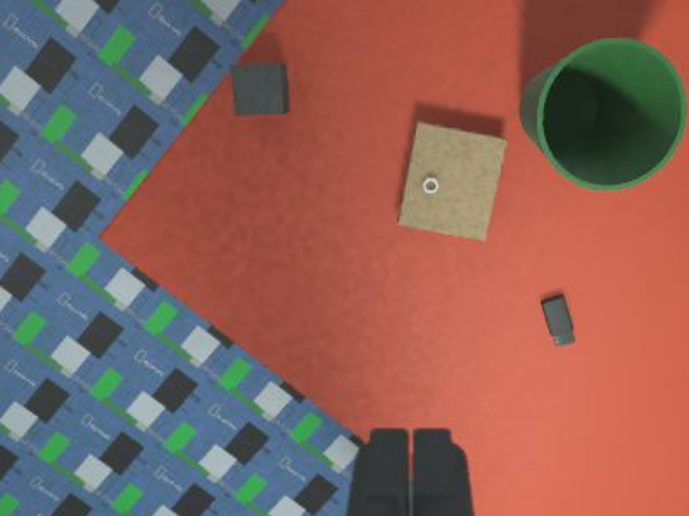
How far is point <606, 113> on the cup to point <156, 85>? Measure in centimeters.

approximately 80.9cm

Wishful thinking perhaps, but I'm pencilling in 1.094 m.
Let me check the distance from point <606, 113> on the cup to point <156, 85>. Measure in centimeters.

approximately 80.9cm

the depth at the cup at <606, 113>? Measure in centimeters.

approximately 45.1cm

